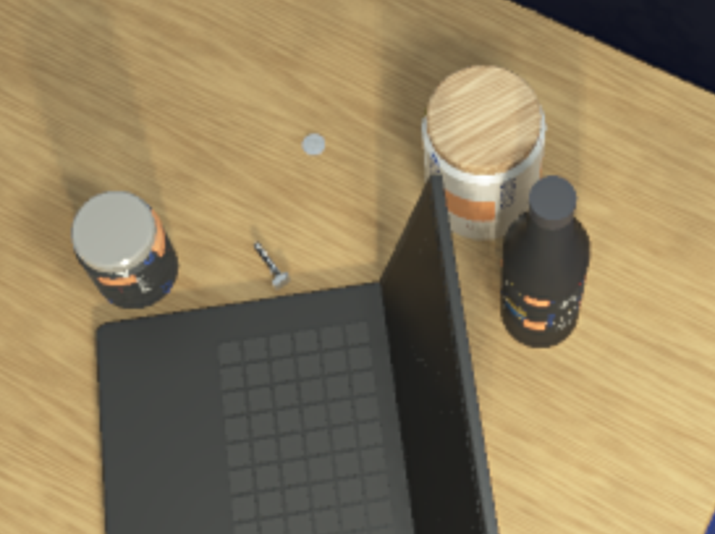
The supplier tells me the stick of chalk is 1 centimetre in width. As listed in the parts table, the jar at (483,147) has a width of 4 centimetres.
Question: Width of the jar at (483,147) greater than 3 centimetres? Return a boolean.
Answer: true

